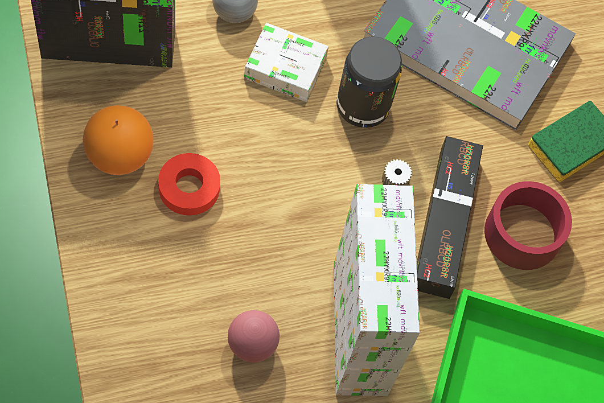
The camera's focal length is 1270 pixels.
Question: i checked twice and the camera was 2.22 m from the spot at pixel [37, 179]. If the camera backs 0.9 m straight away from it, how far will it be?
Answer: 3.12 m

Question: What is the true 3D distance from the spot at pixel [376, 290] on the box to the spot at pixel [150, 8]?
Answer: 0.4 m

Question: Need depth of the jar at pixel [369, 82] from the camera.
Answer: 1.29 m

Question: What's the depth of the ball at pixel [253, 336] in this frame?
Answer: 1.21 m

